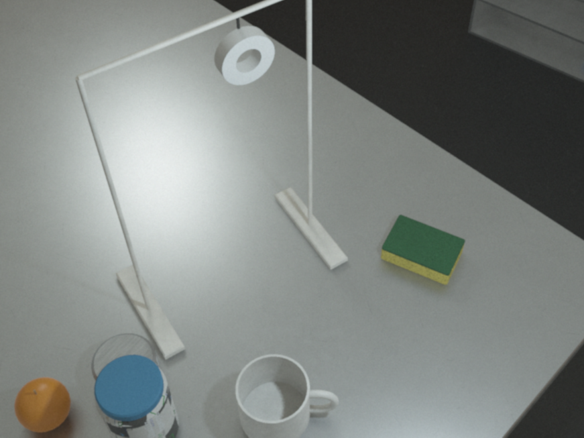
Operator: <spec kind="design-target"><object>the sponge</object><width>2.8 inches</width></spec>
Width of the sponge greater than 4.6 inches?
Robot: No
